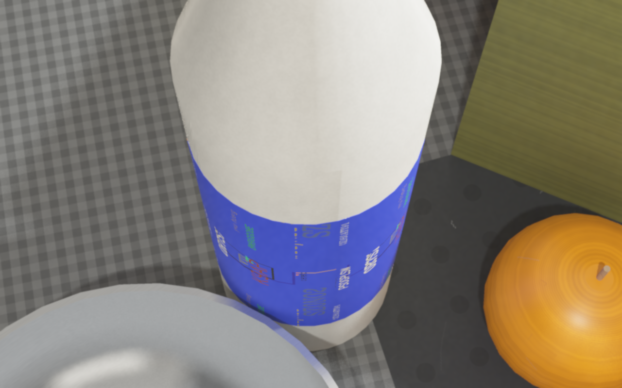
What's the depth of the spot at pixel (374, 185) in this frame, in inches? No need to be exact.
11 inches.

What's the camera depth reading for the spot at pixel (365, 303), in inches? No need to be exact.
15 inches.

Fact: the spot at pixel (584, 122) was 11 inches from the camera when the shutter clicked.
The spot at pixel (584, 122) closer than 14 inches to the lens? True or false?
True.

